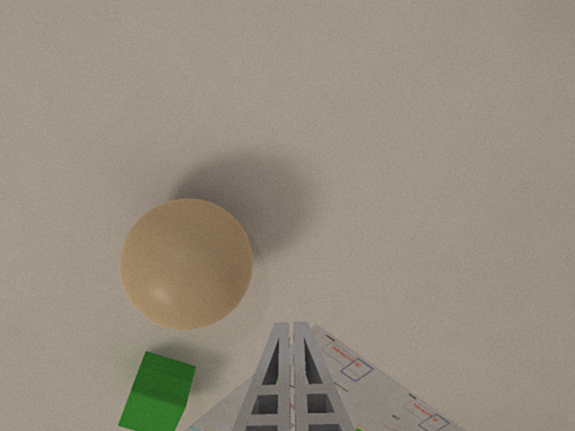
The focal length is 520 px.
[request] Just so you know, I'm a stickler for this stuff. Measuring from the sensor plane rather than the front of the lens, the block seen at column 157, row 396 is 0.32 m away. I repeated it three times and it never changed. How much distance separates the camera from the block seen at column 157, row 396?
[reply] 0.32 m
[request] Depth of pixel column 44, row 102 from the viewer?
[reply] 0.262 m
